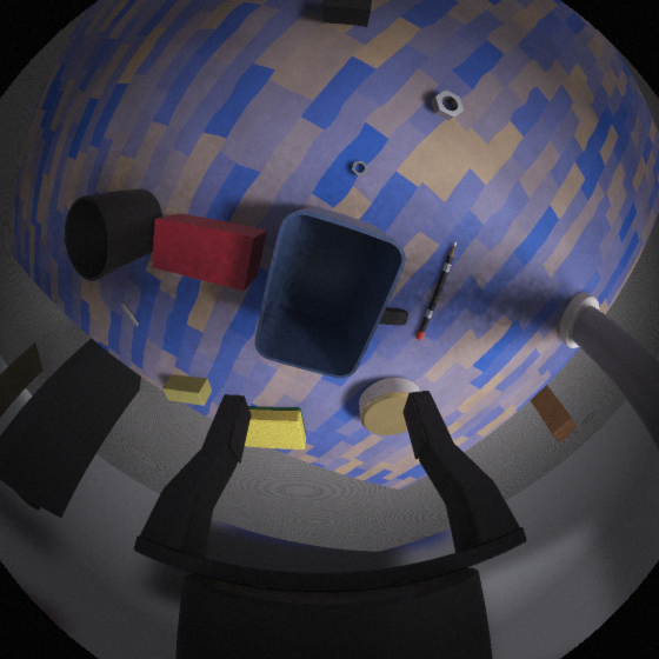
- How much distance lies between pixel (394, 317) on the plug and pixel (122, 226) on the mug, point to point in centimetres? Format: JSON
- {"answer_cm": 28.1}
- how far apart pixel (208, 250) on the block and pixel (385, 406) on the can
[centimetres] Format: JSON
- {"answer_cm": 25.3}
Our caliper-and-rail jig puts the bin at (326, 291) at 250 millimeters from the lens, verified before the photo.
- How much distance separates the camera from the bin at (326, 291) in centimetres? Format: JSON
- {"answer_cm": 25}
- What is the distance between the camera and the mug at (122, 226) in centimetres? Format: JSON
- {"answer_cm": 15.4}
